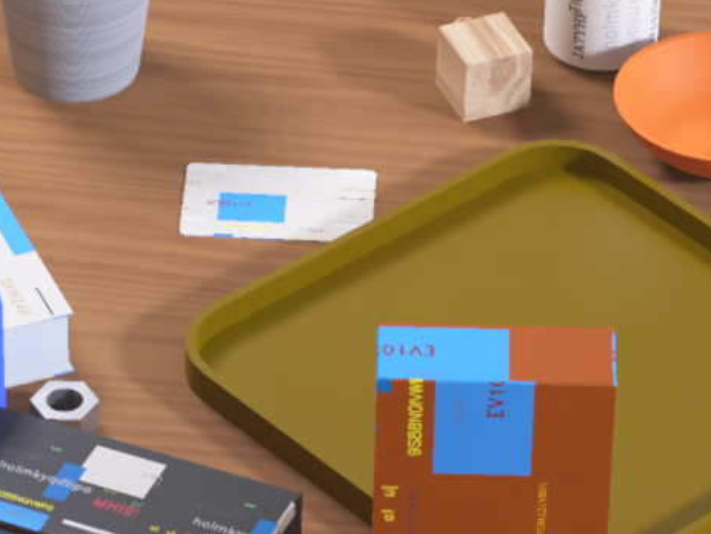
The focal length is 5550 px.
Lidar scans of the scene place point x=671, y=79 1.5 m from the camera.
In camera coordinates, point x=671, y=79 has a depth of 1.5 m.
